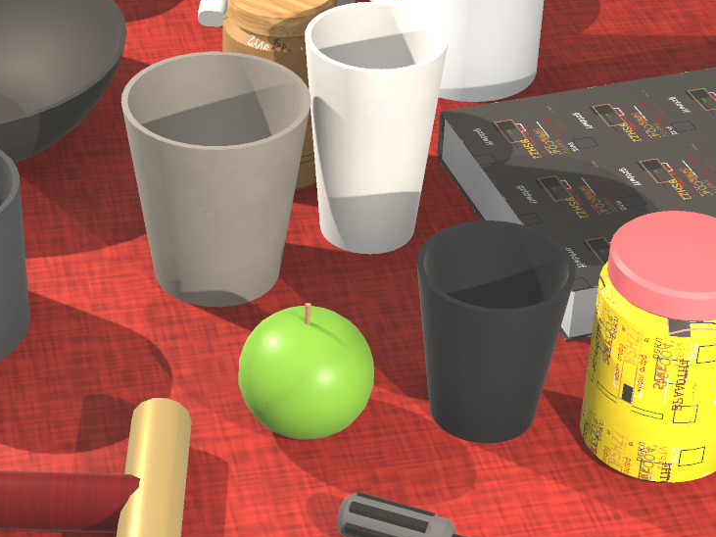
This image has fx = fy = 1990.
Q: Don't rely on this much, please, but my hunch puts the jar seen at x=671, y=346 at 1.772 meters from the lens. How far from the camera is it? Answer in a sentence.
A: The depth at the jar seen at x=671, y=346 is 0.836 meters.
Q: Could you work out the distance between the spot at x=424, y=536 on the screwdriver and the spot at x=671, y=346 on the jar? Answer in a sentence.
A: Measured point to point, the spot at x=424, y=536 on the screwdriver and the spot at x=671, y=346 on the jar are 0.13 meters apart.
